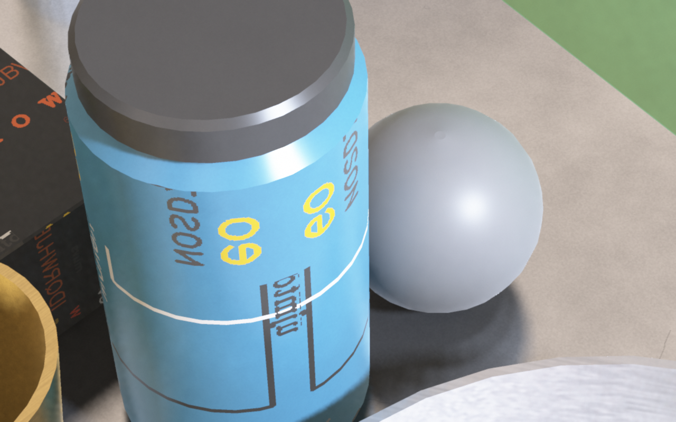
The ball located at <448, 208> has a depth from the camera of 526 millimetres.
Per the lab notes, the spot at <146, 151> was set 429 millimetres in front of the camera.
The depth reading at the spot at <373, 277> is 544 millimetres.
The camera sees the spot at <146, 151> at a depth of 429 millimetres.
